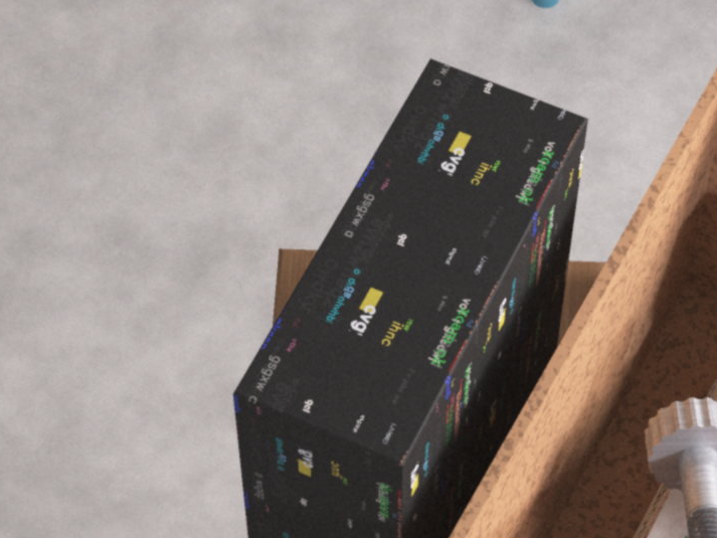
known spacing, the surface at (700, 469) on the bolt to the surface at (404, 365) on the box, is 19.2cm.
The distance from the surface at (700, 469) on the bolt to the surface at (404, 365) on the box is 19.2cm.
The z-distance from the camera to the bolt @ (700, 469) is 115.5cm.
